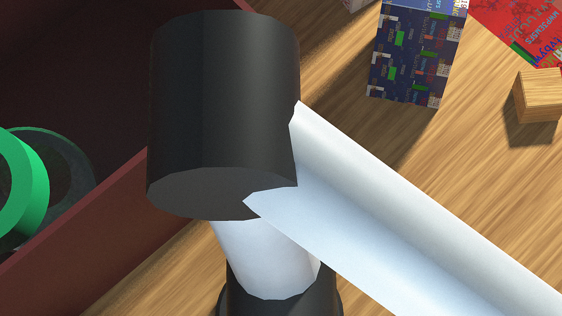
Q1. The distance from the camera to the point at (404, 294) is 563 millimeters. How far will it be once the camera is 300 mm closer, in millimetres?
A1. 263

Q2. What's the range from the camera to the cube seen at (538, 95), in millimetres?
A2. 956

